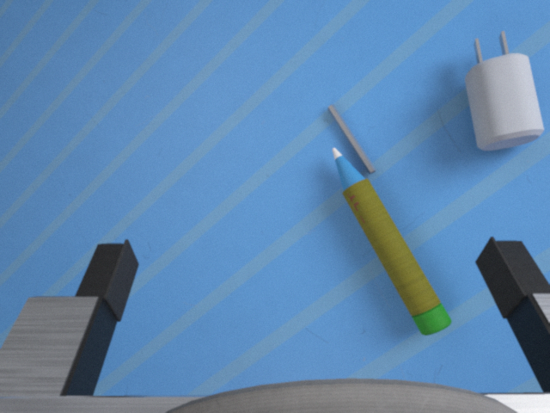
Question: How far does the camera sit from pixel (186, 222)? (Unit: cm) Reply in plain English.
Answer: I'd say 28.3 centimetres.

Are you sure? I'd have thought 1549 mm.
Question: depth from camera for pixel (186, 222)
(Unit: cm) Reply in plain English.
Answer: 28.3 centimetres or so.

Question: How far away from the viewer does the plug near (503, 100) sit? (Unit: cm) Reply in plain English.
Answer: It's 18.6 centimetres away.

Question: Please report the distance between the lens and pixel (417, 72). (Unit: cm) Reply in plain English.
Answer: About 22.9 centimetres from the camera.

